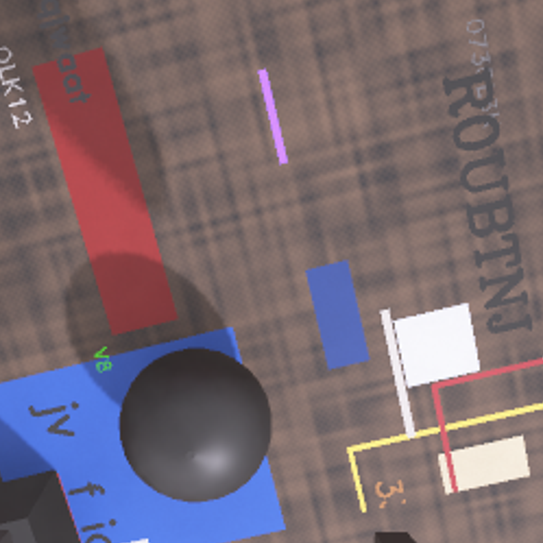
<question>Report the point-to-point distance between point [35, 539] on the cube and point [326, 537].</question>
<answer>I get 85 mm.</answer>
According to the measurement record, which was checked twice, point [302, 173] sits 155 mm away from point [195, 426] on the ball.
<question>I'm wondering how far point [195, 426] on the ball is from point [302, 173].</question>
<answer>I get 155 mm.</answer>
